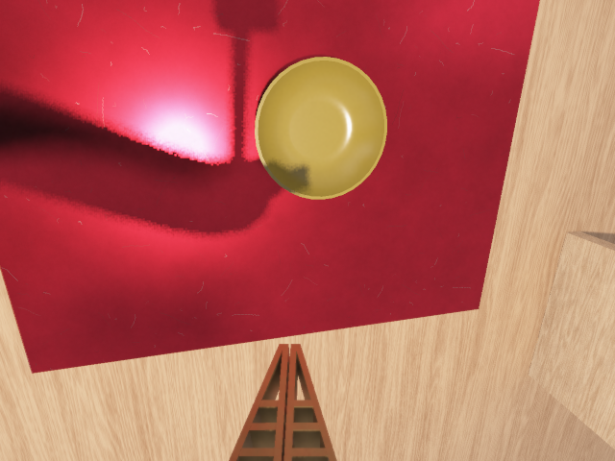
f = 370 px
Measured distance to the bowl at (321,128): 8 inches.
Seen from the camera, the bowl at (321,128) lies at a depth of 8 inches.
